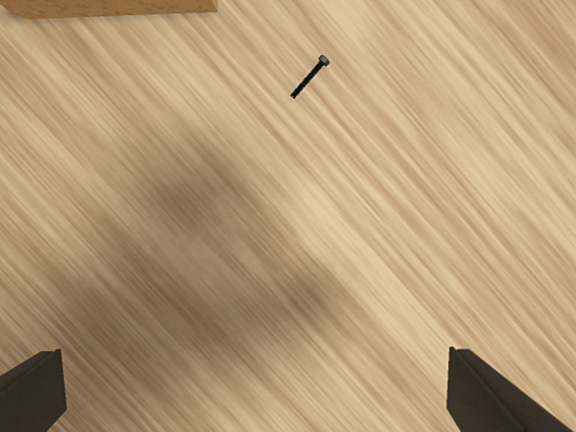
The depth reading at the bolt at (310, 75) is 0.175 meters.
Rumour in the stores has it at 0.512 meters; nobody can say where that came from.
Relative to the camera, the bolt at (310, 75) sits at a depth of 0.175 meters.
